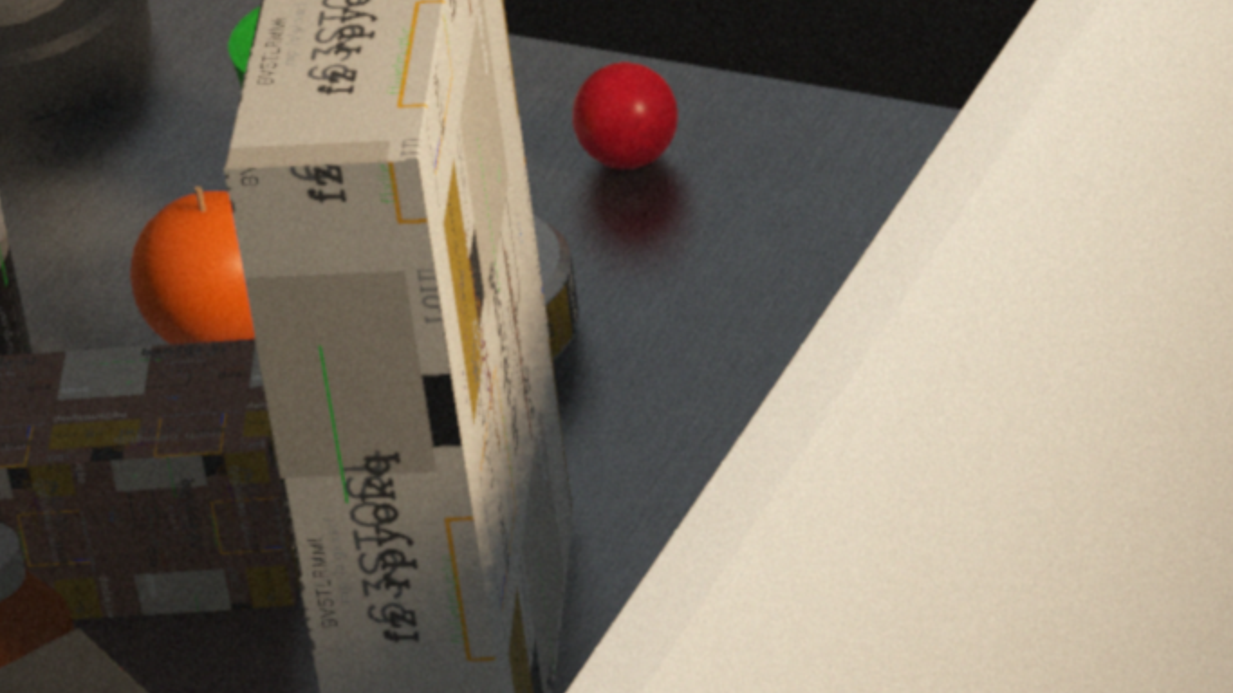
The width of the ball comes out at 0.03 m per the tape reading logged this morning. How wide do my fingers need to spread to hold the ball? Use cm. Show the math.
Actual size ≈ 3.0 cm (as stated)
So the width is 3.0 cm.
